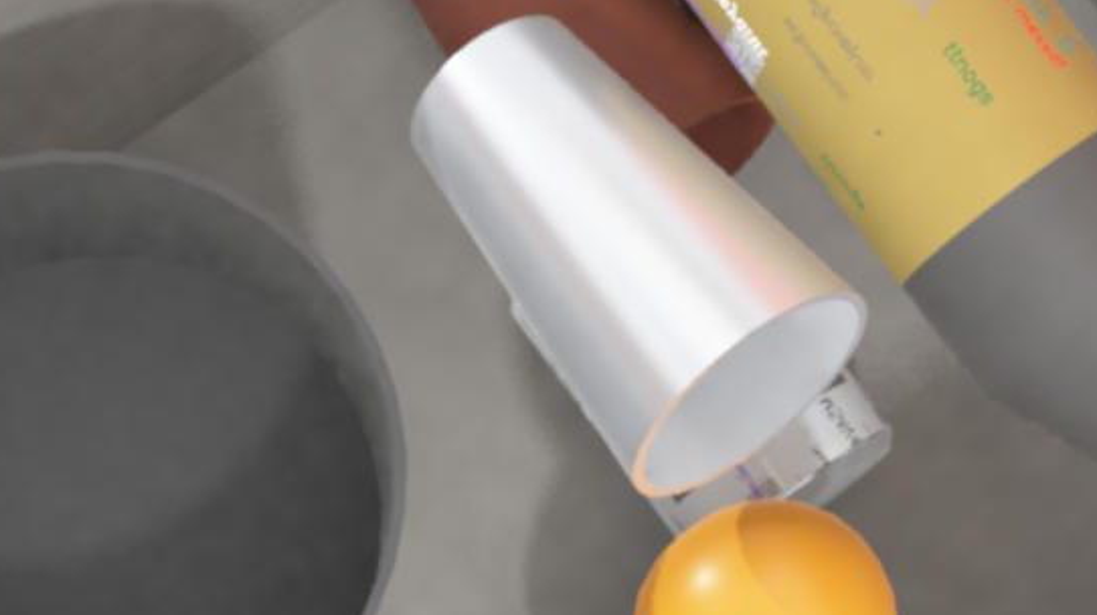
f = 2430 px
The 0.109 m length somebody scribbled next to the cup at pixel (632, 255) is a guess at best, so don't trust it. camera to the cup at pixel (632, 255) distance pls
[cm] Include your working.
True size ≈ 12.9 cm
Edges: (435, 79), (784, 428)
Apparent size = √((784 - 435)² + (428 - 79)²) = 494 px
Distance = focal length × true size / apparent size = 2430 × 12.9 / 494 = 63.5 cm
